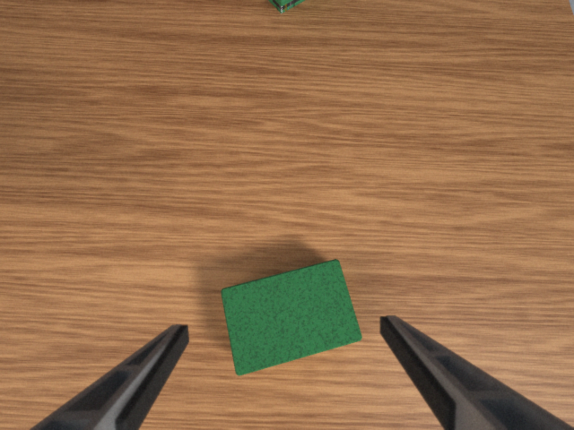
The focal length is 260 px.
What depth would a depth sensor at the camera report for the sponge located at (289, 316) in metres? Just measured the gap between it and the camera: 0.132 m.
0.132 m
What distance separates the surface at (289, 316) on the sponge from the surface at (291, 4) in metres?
approximately 0.236 m
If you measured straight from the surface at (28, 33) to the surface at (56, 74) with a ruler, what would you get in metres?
approximately 0.048 m
